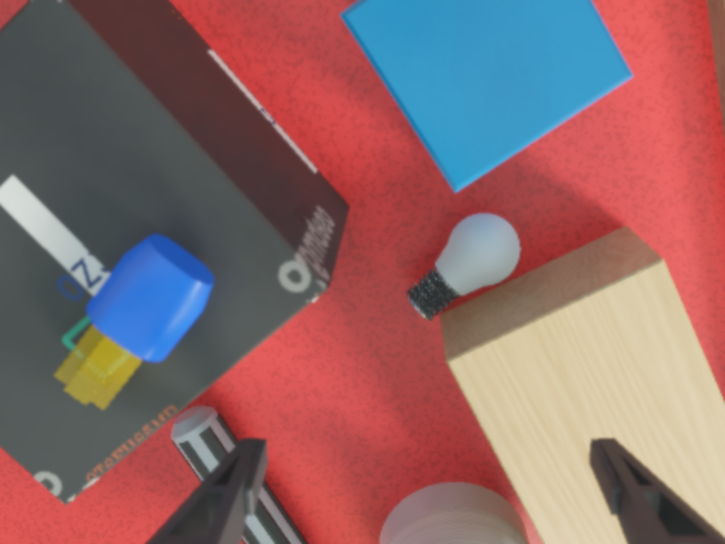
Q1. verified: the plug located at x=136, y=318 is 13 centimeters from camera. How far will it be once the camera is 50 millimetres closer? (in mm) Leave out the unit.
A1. 80

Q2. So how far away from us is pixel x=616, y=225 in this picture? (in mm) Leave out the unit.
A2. 198

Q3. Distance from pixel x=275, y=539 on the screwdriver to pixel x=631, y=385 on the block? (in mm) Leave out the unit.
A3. 96

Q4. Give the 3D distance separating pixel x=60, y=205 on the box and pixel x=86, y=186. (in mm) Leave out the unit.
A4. 5

